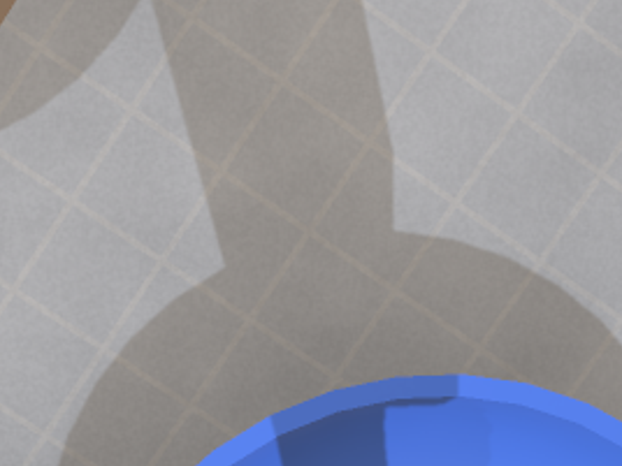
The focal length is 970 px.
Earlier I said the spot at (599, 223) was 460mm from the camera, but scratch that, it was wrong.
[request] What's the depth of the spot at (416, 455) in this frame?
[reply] 147mm, roughly.
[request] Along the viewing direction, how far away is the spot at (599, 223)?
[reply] It's about 161mm away.
